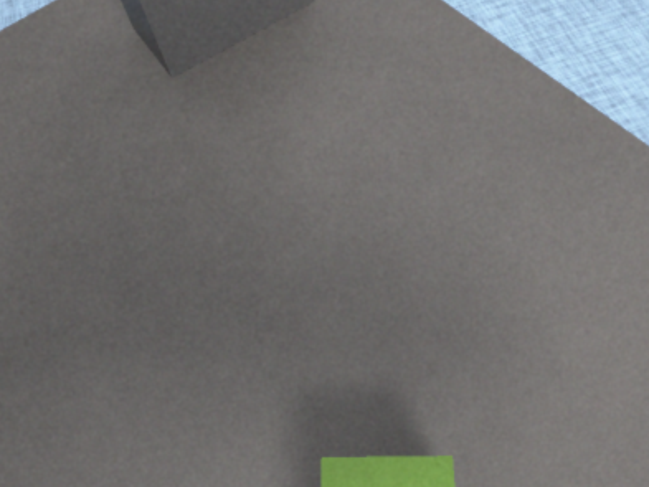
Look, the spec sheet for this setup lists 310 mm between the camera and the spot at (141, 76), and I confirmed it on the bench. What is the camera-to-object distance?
310 mm
